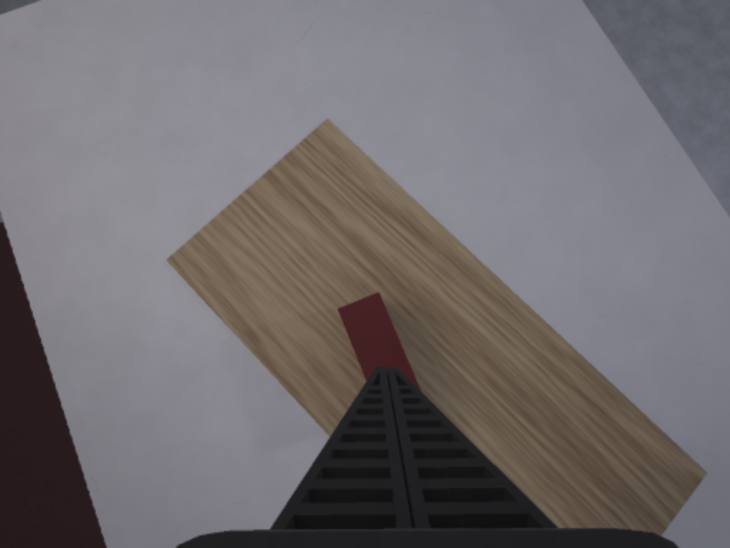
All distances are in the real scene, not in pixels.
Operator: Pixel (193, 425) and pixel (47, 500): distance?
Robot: 421 mm.
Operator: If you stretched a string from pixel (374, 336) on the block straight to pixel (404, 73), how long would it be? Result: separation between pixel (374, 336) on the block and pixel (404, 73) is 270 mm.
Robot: 270 mm.
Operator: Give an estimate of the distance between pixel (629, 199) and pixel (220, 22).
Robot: 449 mm.
